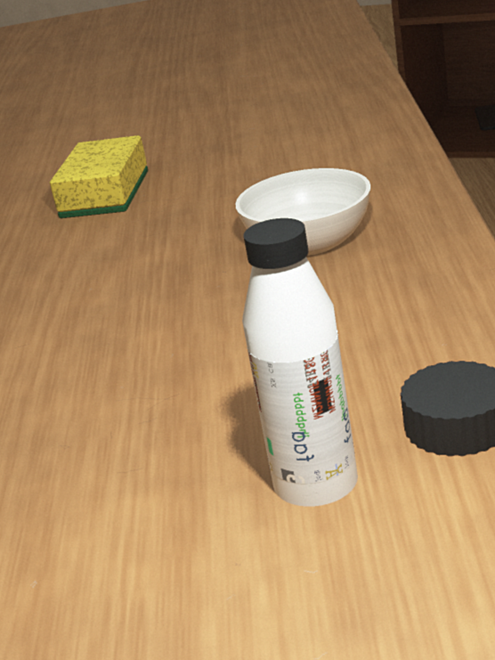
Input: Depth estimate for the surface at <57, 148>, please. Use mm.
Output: 1205 millimeters.
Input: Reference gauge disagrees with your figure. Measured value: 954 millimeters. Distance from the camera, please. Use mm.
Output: 954 millimeters.
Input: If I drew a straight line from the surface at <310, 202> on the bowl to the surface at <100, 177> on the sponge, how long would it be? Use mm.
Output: 160 millimeters.
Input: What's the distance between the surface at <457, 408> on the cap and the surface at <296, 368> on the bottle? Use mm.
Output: 84 millimeters.
